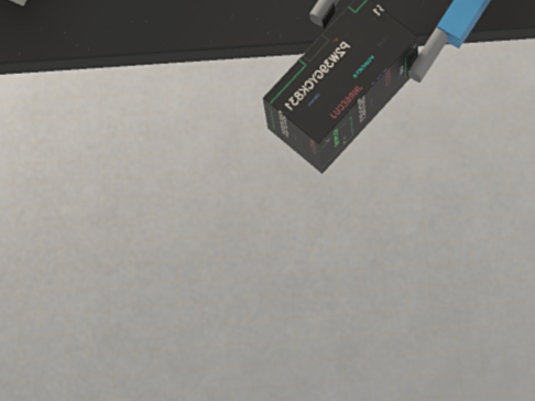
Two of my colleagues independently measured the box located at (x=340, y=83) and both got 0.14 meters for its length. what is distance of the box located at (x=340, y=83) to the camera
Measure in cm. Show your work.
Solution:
Actual span: about 14.0 cm, as given
Opposite edges: (286, 142), (397, 21)
Span in the image = sqrt((397 - 286)^2 + (142 - 21)^2) = 164 px
Focal length: about 2910 px
Distance from the camera = focal length * actual span / span in the image = 2910 * 14.0 / 164 = 248.4 cm
